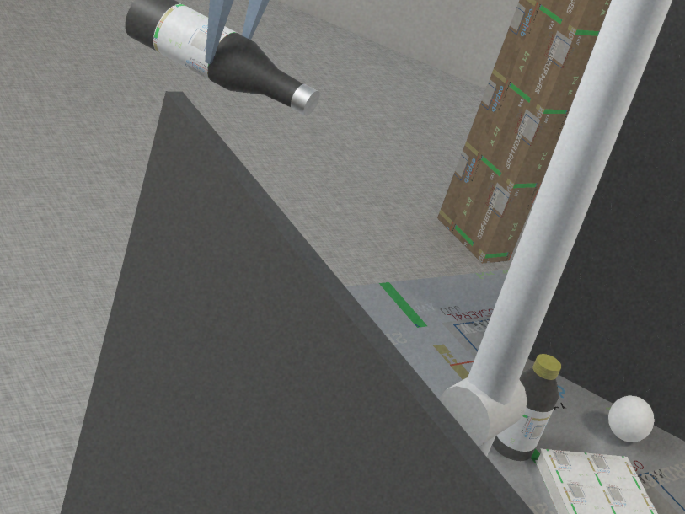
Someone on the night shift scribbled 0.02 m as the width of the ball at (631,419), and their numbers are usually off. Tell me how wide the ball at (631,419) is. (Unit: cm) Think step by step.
Depth ≈ 141.8 cm
Edge pixels: (615, 402), (647, 435)
Size in the image = √((647 − 615)² + (435 − 402)²) = 46 px
Focal length ≈ 1140 px
True size = depth × size in the image ÷ focal length = 141.8 × 46 ÷ 1140 = 5.7 cm
